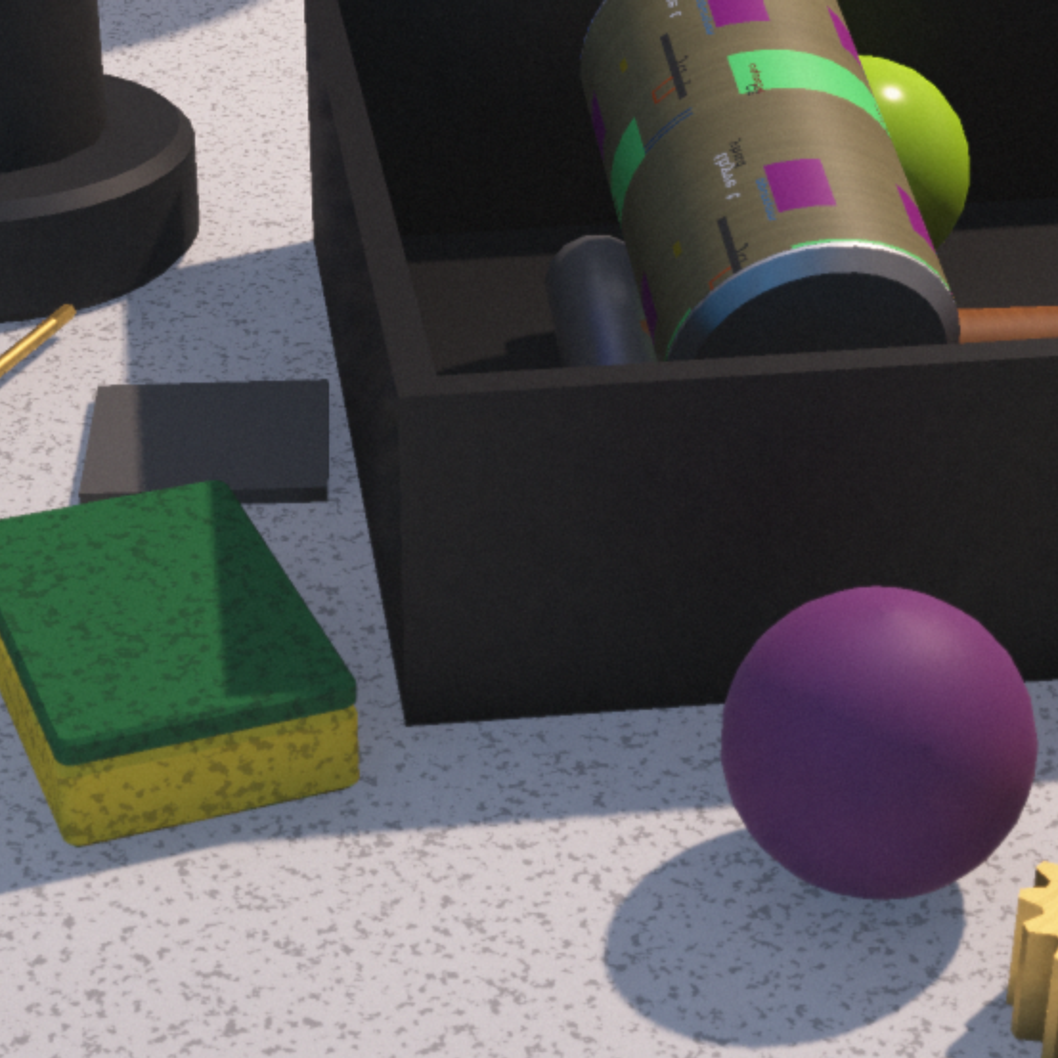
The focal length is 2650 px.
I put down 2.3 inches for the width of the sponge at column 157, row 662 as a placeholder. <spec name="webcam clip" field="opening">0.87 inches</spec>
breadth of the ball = 2.2 inches.
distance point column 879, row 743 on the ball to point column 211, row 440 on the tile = 9.4 inches.
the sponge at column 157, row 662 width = 2.6 inches.
